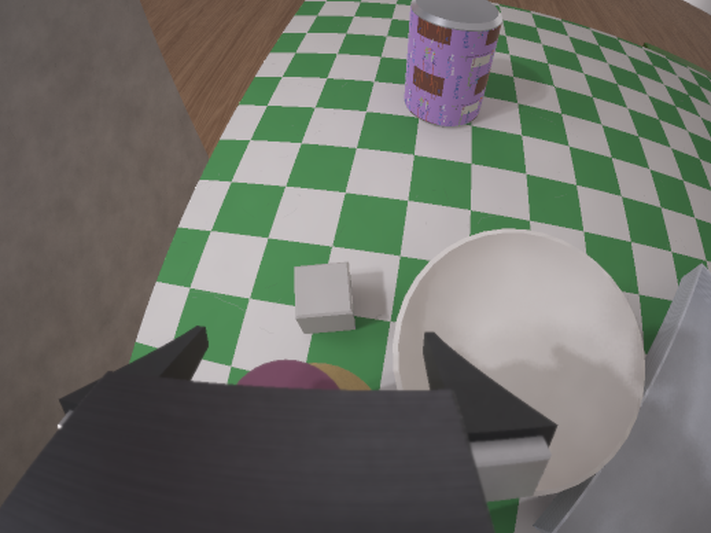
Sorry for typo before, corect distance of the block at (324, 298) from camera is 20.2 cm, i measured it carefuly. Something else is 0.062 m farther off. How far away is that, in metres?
0.264 m.
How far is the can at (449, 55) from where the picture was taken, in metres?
Approximately 0.232 m.
